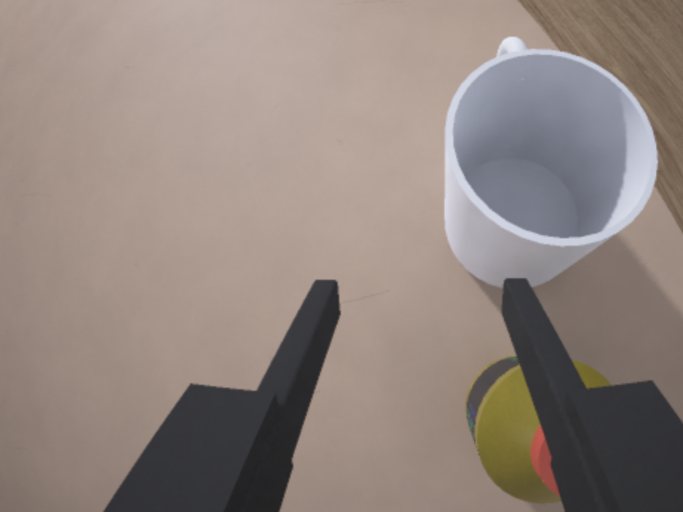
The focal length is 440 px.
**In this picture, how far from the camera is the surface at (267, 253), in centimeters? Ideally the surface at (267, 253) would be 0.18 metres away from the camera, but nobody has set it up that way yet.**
Looks like 29.3cm.

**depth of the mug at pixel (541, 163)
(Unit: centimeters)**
25.6cm or so.

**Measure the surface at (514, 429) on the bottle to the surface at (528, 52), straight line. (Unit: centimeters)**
Somewhere around 15.4cm.

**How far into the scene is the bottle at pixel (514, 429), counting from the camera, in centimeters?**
13.7cm from the camera.

